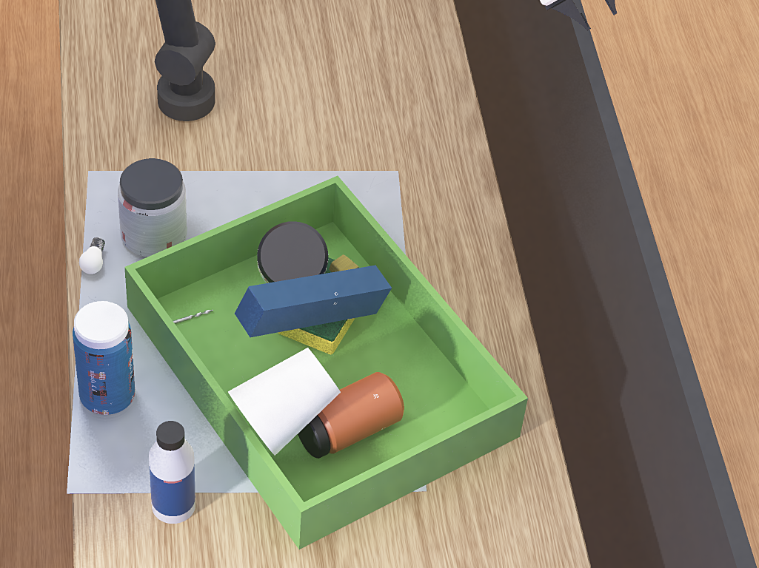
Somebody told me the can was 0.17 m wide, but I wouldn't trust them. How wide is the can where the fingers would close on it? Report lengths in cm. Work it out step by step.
Distance ≈ 214.9 cm
Opposite edges: (257, 255), (325, 244)
Size in pixels = √((325 − 257)² + (255 − 244)²) = 69 px
Focal length ≈ 1800 px
Actual size = distance × size in pixels / focal length = 214.9 × 69 / 1800 = 8.2 cm
